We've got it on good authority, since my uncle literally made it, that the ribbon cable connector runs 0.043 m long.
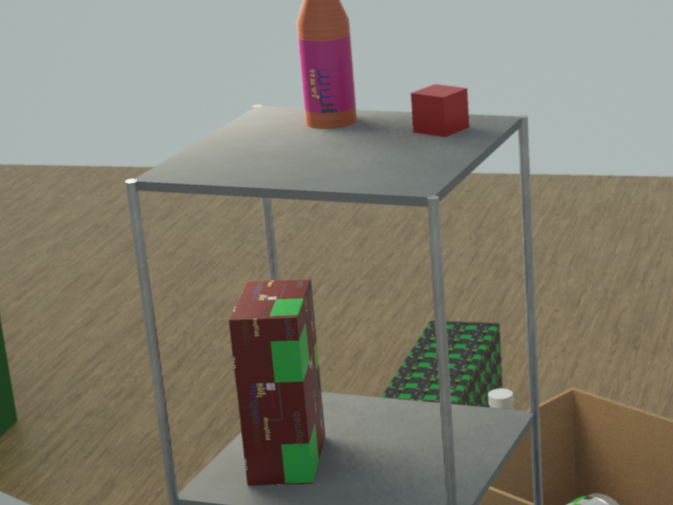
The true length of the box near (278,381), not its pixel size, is 0.2 m.
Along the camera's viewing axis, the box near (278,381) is 1.5 m out.
